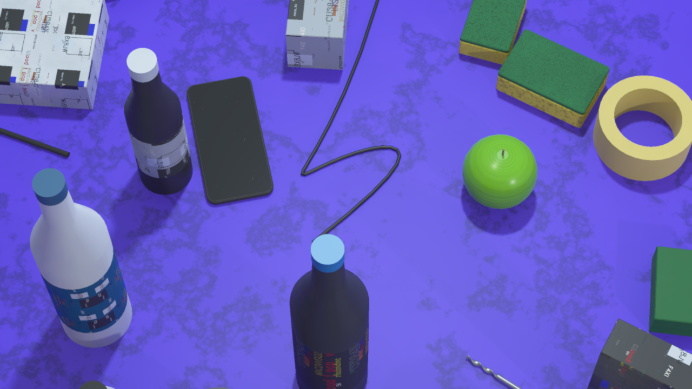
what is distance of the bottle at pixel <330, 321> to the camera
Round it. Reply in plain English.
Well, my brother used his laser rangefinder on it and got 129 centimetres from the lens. The answer is 129 centimetres.
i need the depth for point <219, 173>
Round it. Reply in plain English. It's 156 centimetres away.
